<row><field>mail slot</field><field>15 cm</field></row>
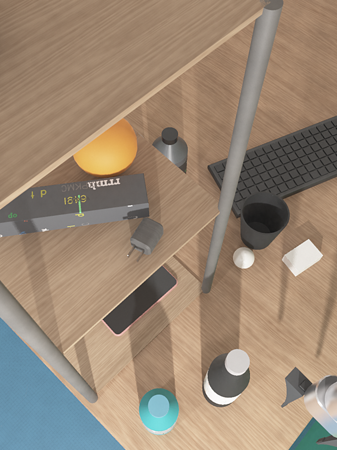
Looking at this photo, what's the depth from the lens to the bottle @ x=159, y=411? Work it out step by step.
True size ≈ 5.8 cm
Opposite edges: (139, 411), (178, 411)
Size in the image = 178 - 139 = 39 px
Focal length ≈ 500 px
Distance = focal length × true size / size in the image = 500 × 5.8 / 39 = 74.4 cm
